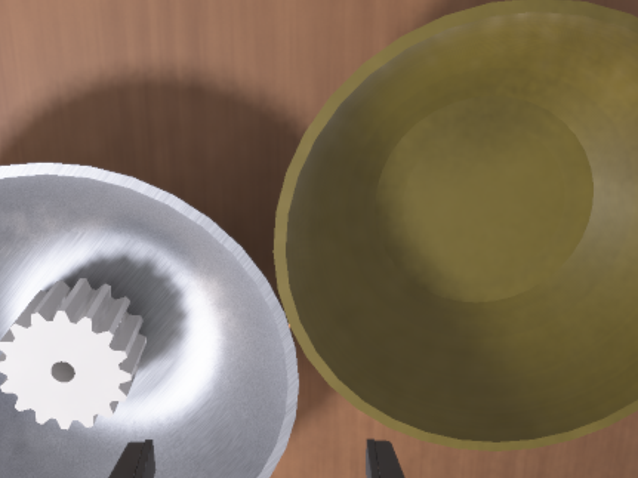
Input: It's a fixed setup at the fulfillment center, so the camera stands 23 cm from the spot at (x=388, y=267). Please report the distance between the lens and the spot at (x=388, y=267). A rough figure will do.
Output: 23 cm
